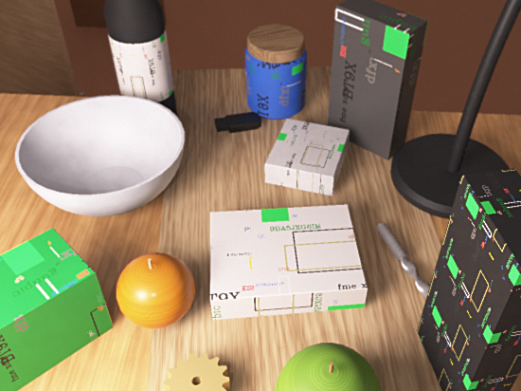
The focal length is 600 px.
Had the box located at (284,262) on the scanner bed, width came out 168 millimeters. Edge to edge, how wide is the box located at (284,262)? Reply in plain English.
Using the given value, 168 millimeters.
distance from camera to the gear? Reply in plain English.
572 millimeters from the camera.
